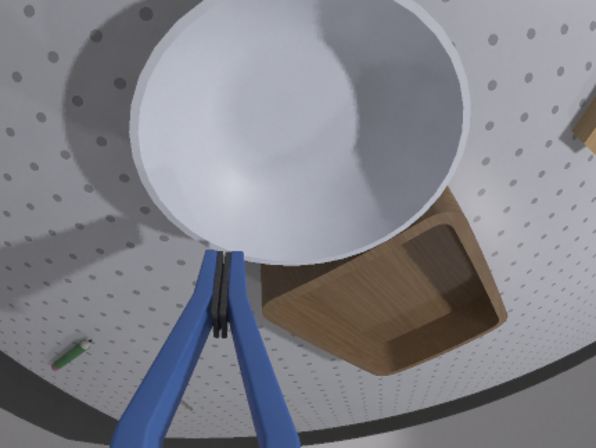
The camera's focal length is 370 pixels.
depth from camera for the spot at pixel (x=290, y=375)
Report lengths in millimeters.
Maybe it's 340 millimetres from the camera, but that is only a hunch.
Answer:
343 millimetres
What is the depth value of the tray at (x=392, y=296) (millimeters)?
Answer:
247 millimetres
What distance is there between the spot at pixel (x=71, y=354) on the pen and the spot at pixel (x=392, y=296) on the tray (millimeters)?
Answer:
279 millimetres
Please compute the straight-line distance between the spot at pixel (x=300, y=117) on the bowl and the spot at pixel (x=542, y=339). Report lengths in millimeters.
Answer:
457 millimetres
